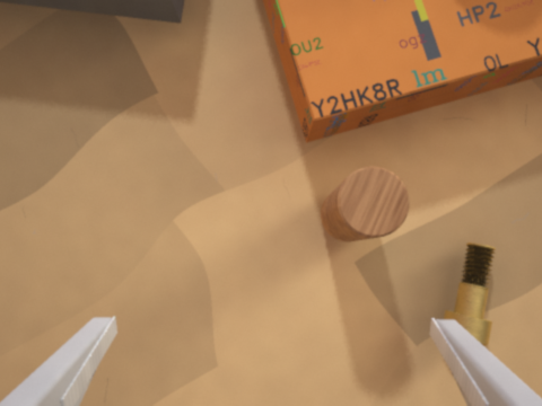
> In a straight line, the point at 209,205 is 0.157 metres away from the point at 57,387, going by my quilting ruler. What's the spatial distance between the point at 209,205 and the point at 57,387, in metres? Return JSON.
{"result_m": 0.157}
